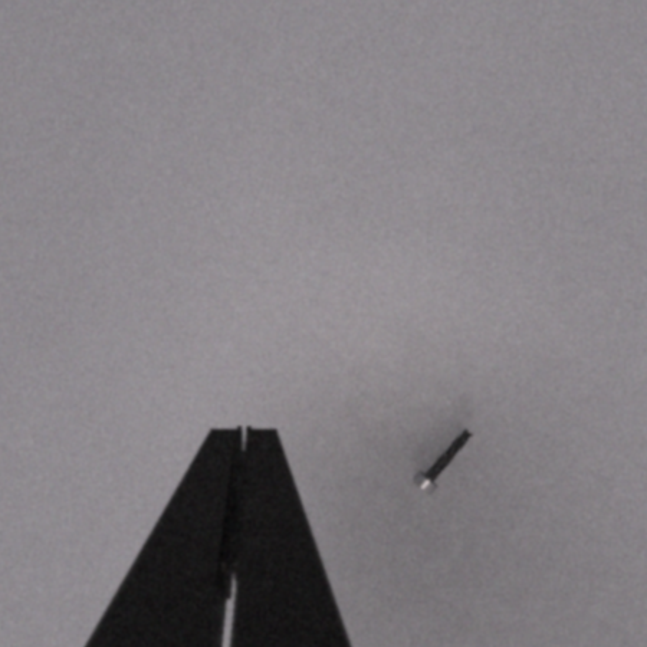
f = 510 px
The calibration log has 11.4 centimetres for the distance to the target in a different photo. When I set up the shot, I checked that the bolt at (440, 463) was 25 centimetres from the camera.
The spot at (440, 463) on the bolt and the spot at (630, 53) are 21.4 centimetres apart.
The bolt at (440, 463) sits 25 centimetres from the camera.
